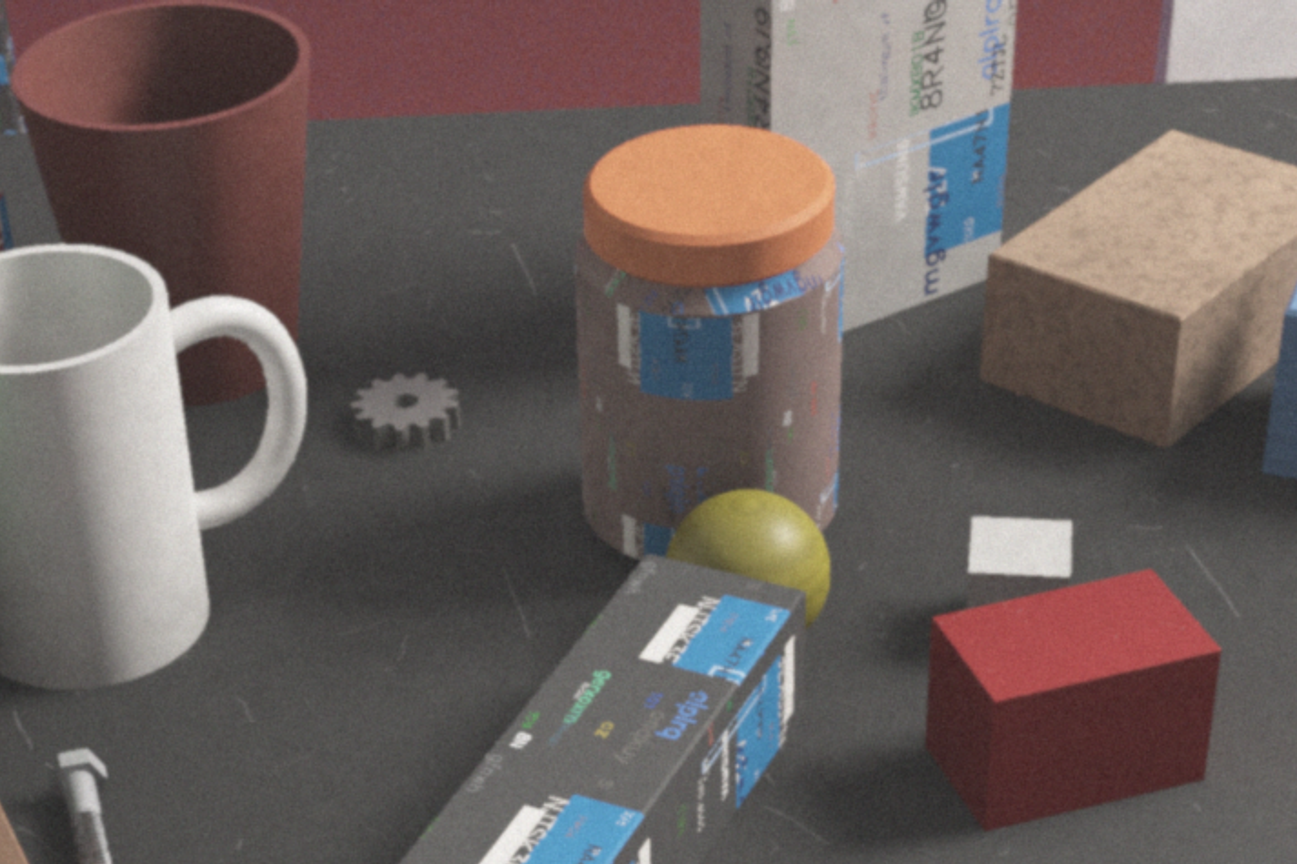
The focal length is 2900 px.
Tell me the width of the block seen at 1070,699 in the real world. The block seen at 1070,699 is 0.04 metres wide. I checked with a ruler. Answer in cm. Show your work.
Physical size ≈ 4.0 cm (given)
No estimate is needed, so the answer is 4.0 cm.
